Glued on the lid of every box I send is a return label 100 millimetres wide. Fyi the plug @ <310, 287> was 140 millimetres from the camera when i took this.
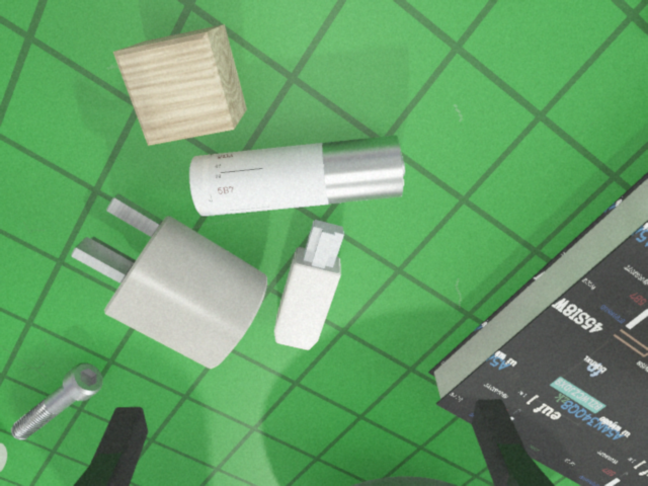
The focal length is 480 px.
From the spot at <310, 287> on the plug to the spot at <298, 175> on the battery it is 36 millimetres.
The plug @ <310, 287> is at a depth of 140 millimetres.
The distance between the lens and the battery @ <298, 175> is 119 millimetres.
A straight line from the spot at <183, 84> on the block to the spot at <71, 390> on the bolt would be 113 millimetres long.
